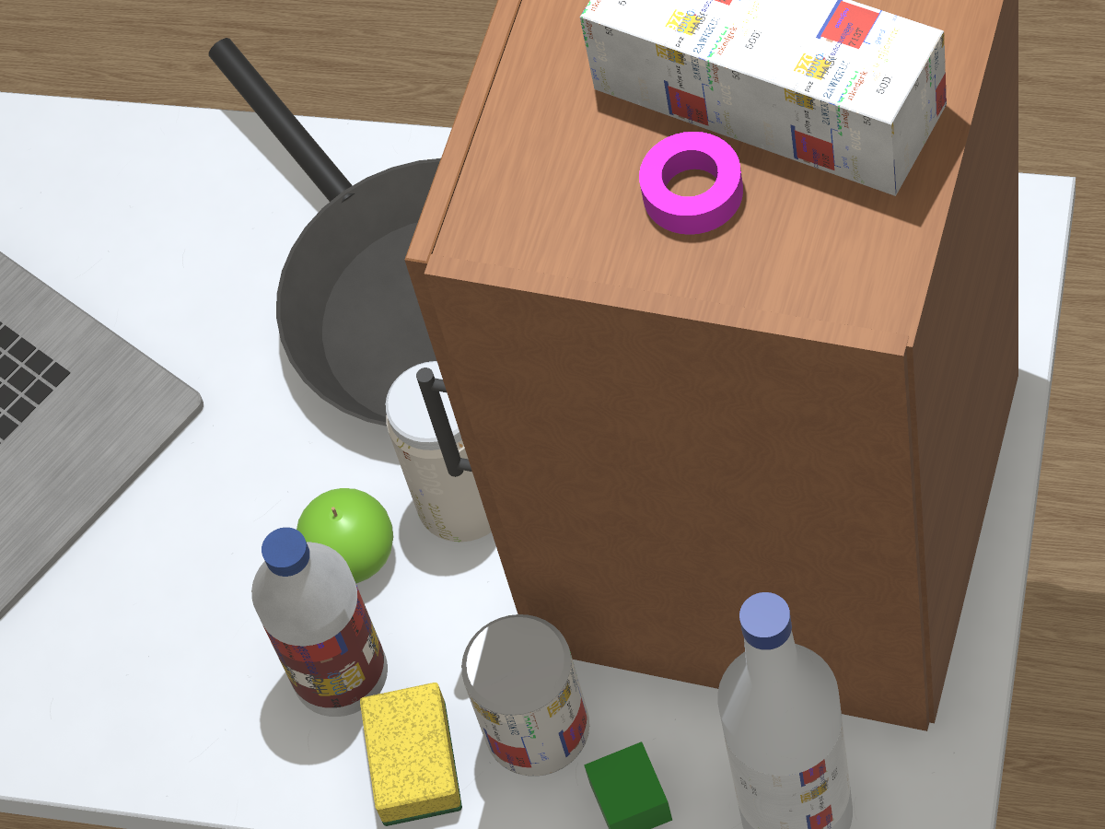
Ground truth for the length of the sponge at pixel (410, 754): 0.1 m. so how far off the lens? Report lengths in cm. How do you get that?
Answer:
Actual span = 10.0 cm (from the question)
Opposite edges: (399, 689), (420, 818)
Span in pixels = √((420 - 399)² + (818 - 689)²) = 131 px
Focal length ≈ 3010 px
Depth = focal length × actual span / span in pixels = 3010 × 10.0 / 131 = 229.8 cm
